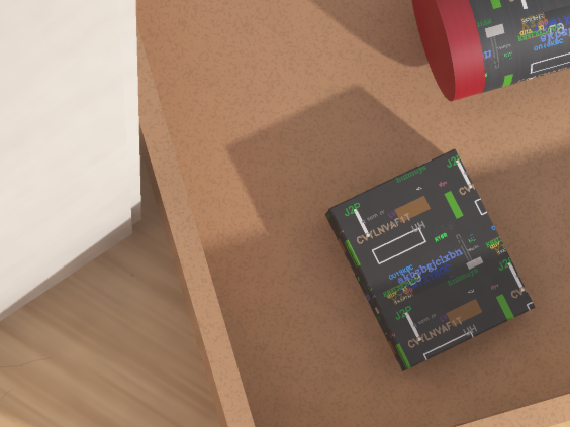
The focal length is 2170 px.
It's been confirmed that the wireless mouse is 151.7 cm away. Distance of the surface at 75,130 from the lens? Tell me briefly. Along the camera's viewing axis, the surface at 75,130 is 70.2 cm out.
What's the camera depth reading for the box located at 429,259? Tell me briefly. The box located at 429,259 sits 105.8 cm from the camera.
